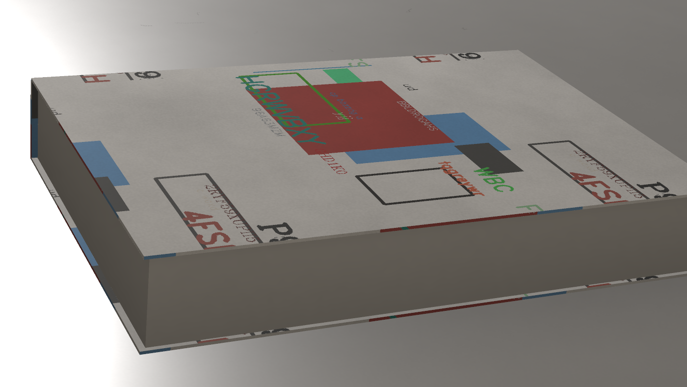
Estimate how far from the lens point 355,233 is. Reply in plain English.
The camera is separated from point 355,233 by 15.3in.
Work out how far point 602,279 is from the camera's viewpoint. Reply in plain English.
The distance between the lens and point 602,279 is 17.2in.
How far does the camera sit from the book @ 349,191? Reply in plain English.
The book @ 349,191 sits 16.2in from the camera.
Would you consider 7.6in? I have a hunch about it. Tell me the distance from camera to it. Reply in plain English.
The z-distance from the camera to the book @ 349,191 is 16.2in.
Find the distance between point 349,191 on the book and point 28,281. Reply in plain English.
Measured in 3D, the distance from point 349,191 on the book to point 28,281 is 3.8in.
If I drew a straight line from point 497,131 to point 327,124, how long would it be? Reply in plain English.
The Euclidean distance from point 497,131 to point 327,124 measures 2.3in.
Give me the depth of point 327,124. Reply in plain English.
Relative to the camera, point 327,124 sits at a depth of 18in.
